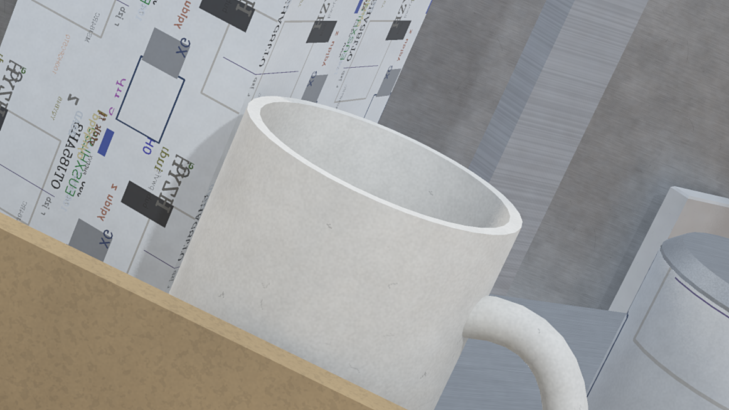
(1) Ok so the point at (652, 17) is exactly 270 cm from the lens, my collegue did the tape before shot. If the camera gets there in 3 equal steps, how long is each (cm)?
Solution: 90
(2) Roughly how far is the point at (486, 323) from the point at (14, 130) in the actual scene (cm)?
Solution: 13.6
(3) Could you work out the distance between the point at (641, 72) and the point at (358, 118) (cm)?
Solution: 238.8
